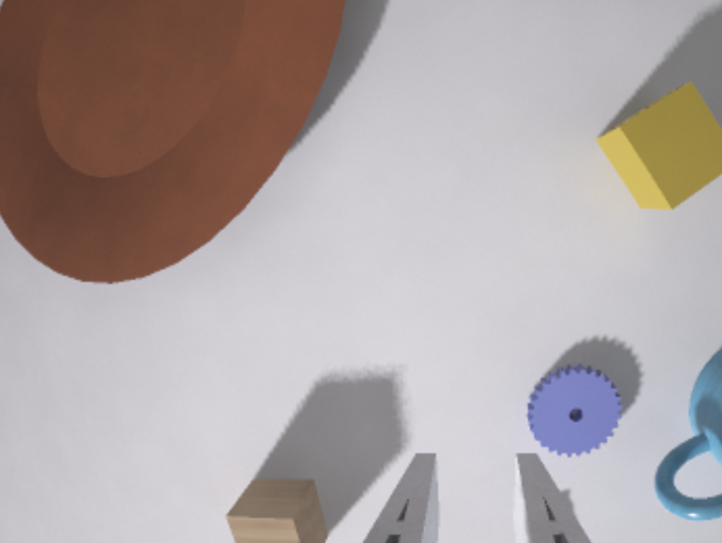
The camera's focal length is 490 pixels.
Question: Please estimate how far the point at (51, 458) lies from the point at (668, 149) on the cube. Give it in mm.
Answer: roughly 423 mm

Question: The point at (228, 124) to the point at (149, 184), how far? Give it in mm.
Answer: Around 56 mm, point to point.

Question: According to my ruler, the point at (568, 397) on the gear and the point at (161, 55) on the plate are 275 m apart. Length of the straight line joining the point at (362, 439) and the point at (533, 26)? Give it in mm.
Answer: I get 221 mm.

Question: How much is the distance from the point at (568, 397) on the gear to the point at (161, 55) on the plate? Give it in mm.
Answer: It looks closer to 275 mm, so I'd double-check that 275 m.

